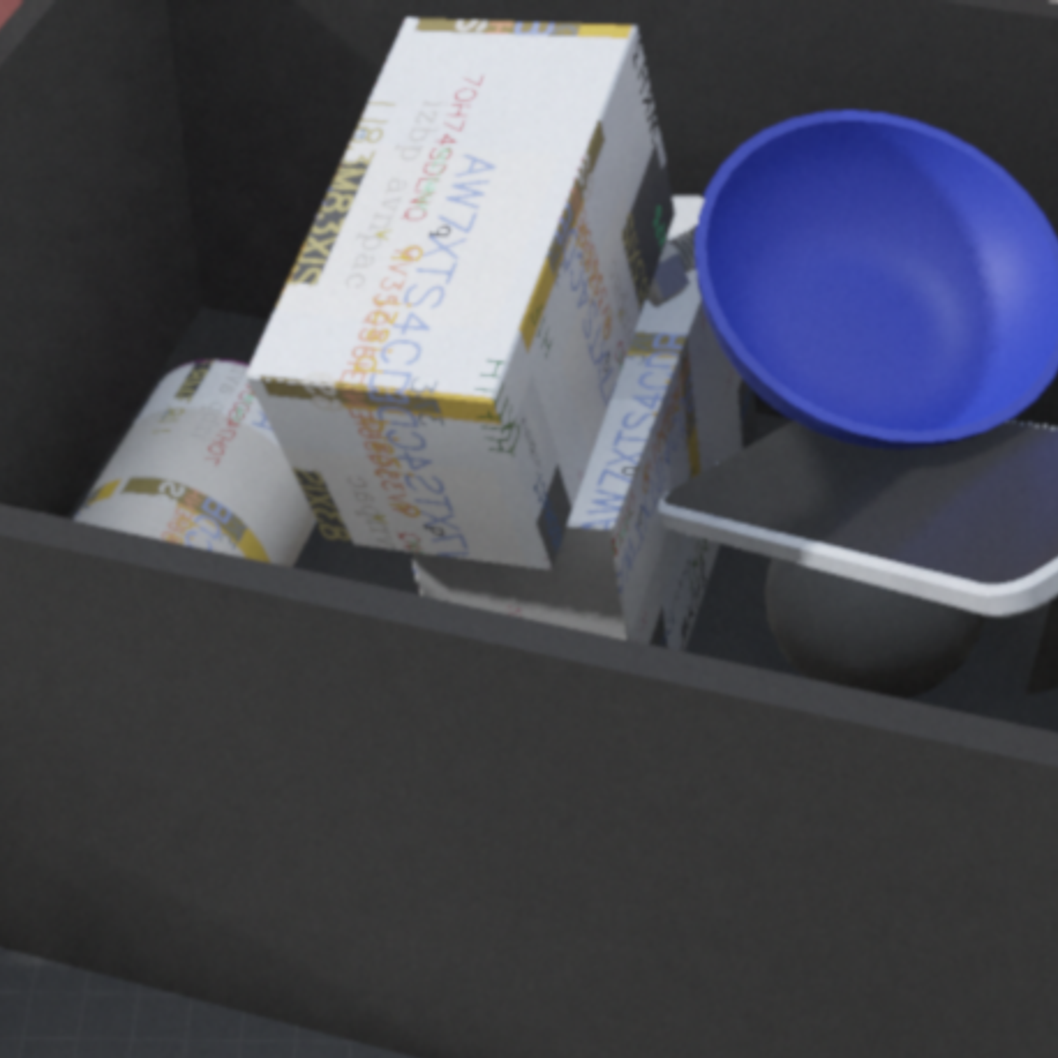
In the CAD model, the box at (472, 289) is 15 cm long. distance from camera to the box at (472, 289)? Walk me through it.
Physical size ≈ 15.0 cm (given)
Endpoints: (374, 543), (556, 24)
Size in the image = √((556 − 374)² + (543 − 24)²) = 550 px
Focal length ≈ 2130 px
Depth = focal length × physical size / size in the image = 2130 × 15.0 / 550 = 58.1 cm
